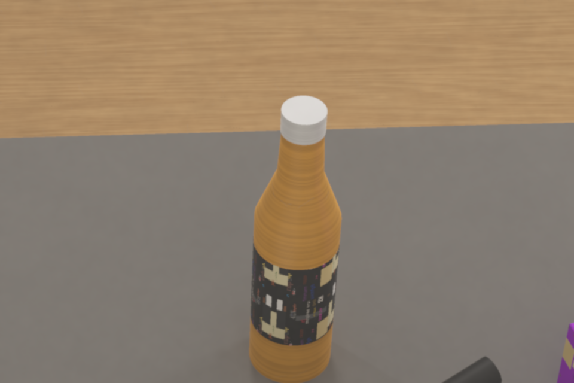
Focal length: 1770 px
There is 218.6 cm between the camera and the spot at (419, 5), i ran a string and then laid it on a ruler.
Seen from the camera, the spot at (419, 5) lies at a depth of 218.6 cm.
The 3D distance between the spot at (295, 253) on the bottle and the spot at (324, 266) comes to 2.3 cm.
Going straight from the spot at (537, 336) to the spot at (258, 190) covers 21.4 cm.
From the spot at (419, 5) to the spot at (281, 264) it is 124.2 cm.
